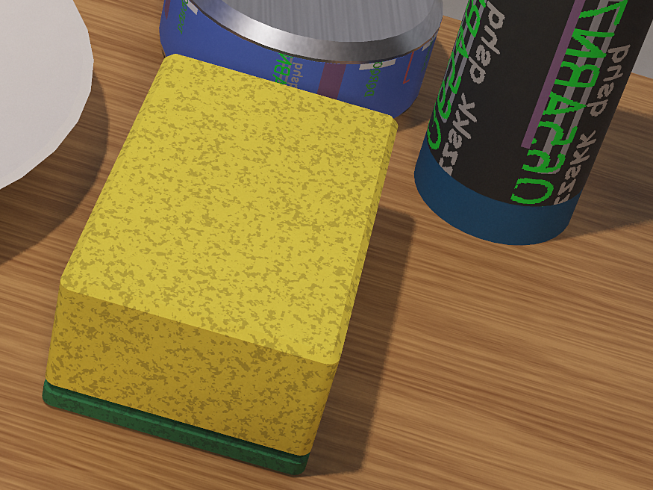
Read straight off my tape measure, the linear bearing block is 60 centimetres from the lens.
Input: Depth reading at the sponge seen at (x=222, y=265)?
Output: about 39.1 centimetres
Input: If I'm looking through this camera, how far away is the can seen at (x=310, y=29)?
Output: about 48.7 centimetres
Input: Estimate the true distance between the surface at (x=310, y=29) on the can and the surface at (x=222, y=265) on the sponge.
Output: about 11.9 centimetres
